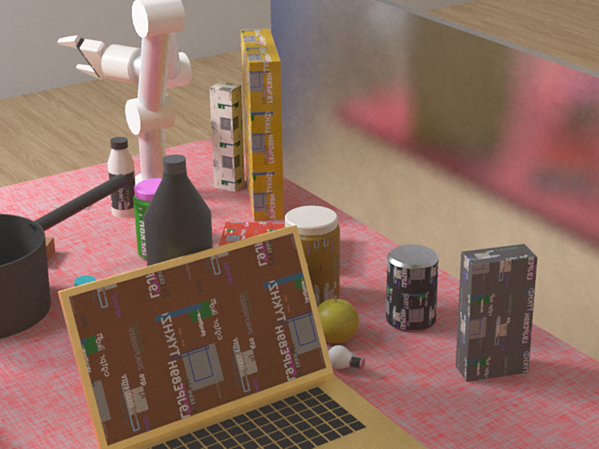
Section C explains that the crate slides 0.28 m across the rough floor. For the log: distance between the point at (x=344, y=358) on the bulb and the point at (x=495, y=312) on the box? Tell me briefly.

Around 0.22 m.

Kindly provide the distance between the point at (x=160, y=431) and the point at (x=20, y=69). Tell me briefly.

Around 3.91 m, point to point.

